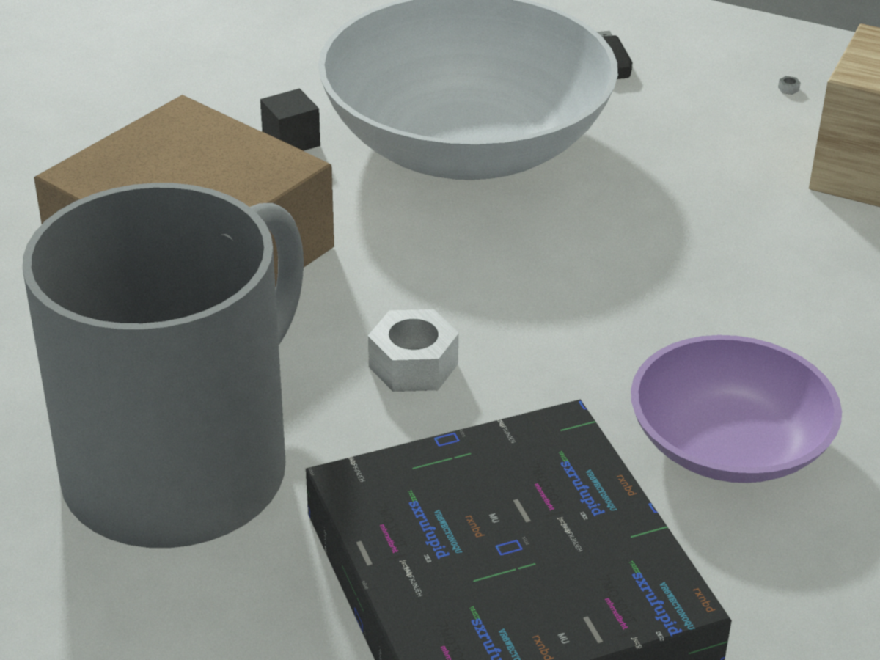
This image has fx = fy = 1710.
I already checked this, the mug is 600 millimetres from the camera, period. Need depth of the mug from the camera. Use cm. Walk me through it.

Depth = 60.0 cm (as stated)
No estimate is needed, so the answer is 60.0 cm.
